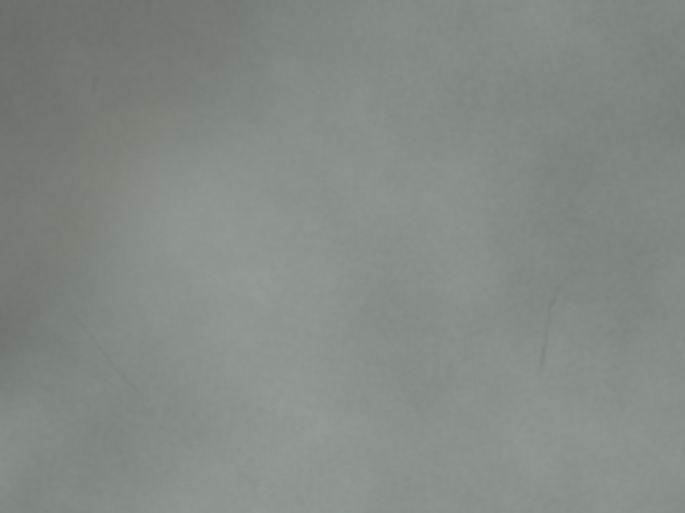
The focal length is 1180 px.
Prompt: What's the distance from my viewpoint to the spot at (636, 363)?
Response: Approximately 0.222 m

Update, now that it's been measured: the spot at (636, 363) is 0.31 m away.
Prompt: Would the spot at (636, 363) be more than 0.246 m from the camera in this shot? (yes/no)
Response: Yes

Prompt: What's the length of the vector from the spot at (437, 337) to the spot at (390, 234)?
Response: Approximately 0.029 m

